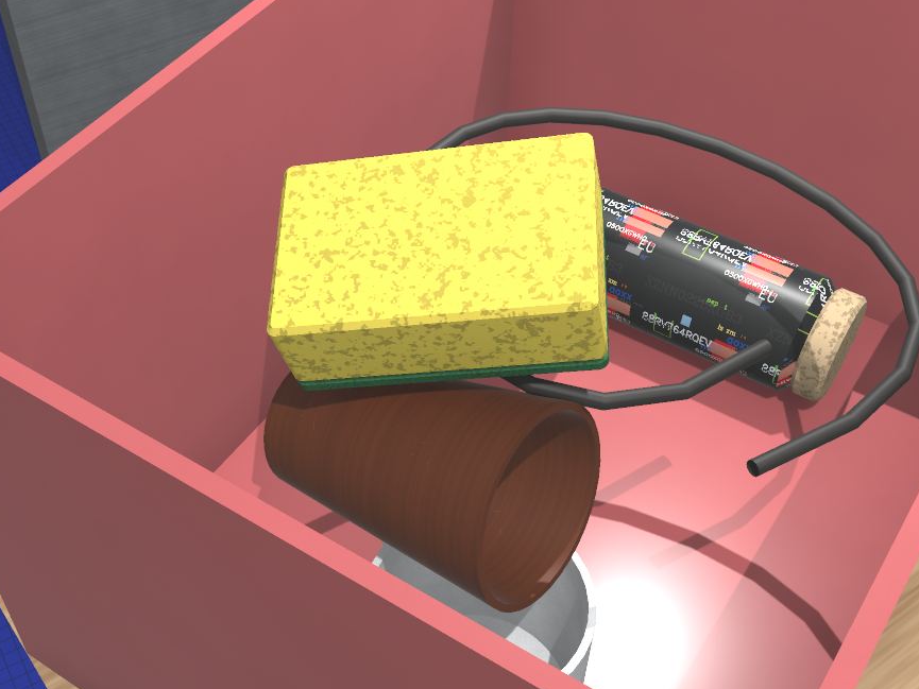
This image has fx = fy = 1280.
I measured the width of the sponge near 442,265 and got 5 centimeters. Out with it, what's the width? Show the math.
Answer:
Real size: about 5.0 cm, as given
Answer: 5.0 cm
